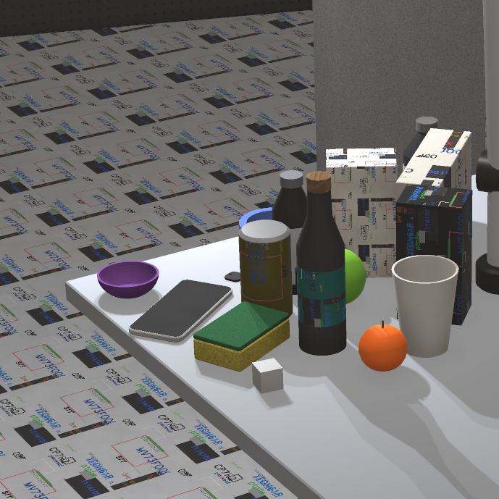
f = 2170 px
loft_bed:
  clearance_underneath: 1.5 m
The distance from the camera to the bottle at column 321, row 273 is 2.66 m.
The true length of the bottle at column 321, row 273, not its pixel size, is 0.24 m.
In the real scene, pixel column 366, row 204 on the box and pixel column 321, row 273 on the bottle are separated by 0.23 m, point to point.
